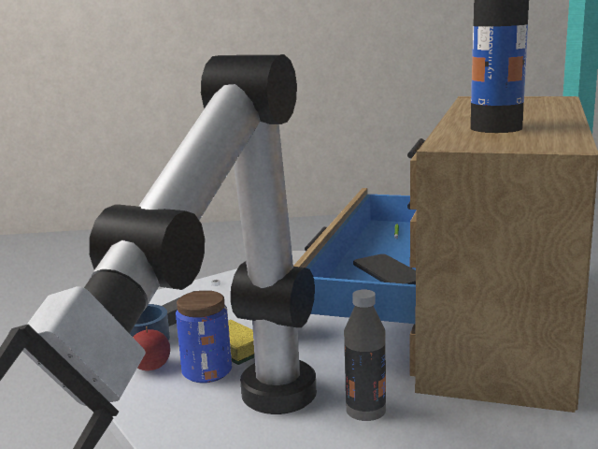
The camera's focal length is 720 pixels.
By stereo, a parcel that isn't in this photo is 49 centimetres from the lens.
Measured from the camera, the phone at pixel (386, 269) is 122.3 centimetres away.
